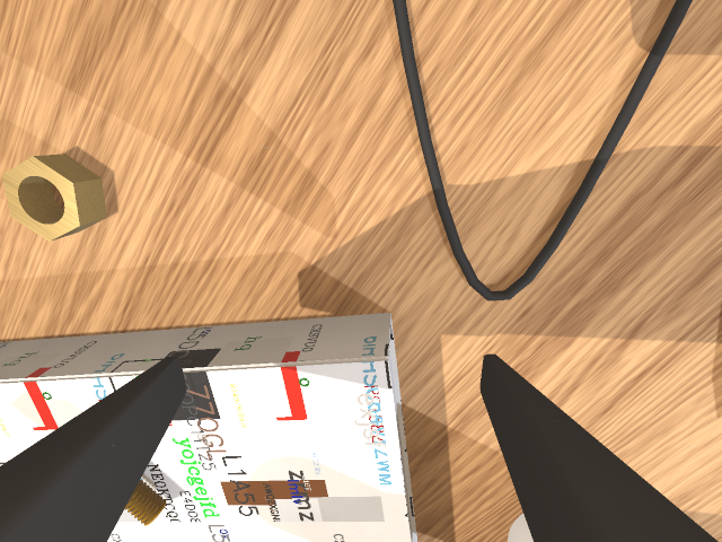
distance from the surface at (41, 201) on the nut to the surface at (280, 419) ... 12cm
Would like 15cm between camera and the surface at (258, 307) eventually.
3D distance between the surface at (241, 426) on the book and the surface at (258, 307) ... 4cm
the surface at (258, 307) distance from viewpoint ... 16cm
